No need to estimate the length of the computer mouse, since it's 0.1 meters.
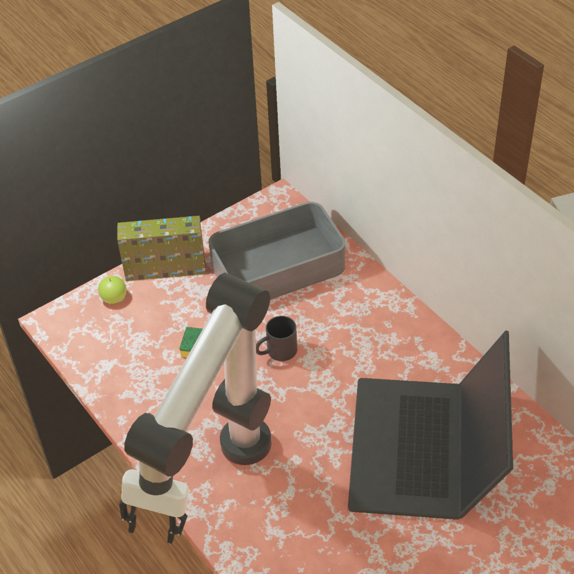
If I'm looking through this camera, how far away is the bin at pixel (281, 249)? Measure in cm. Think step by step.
True span ≈ 33.1 cm
Endpoints: (216, 274), (340, 233)
Span in the image = √((340 − 216)² + (274 − 233)²) = 131 px
Focal length ≈ 1140 px
Depth = focal length × true span ÷ span in the image = 1140 × 33.1 ÷ 131 = 288.0 cm
